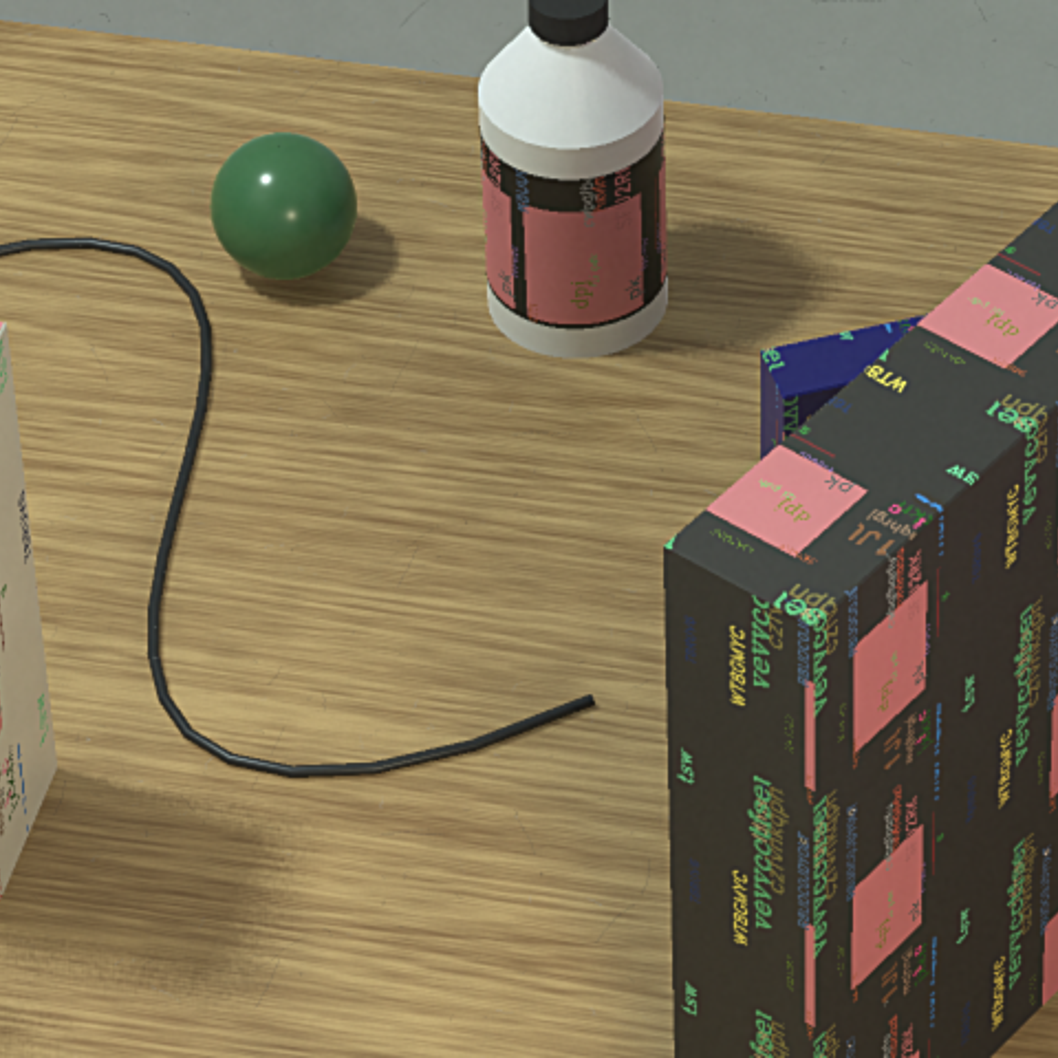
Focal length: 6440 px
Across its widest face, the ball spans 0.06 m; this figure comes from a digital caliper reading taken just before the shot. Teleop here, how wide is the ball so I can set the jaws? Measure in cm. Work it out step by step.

Actual size = 6.0 cm (your figure)
So the width is 6.0 cm.
